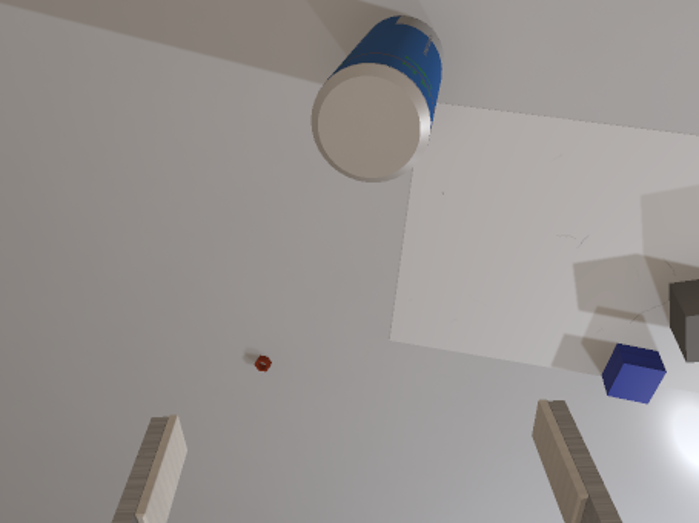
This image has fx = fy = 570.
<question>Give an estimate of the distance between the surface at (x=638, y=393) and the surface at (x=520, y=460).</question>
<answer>0.142 meters</answer>
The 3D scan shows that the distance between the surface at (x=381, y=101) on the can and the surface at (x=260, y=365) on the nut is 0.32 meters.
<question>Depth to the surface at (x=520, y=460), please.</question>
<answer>0.504 meters</answer>
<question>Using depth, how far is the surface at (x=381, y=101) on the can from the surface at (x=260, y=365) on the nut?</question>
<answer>0.32 meters</answer>
